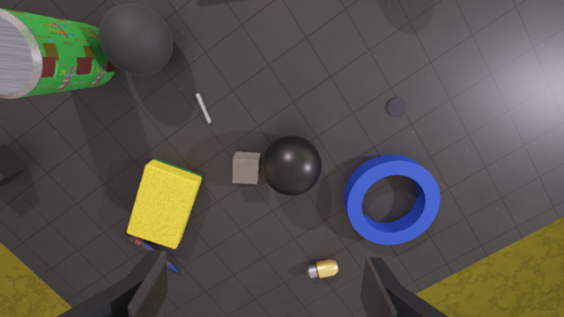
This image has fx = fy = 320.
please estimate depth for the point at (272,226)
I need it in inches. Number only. 16.3
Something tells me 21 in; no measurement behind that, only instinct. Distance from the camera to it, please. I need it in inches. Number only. 16.3
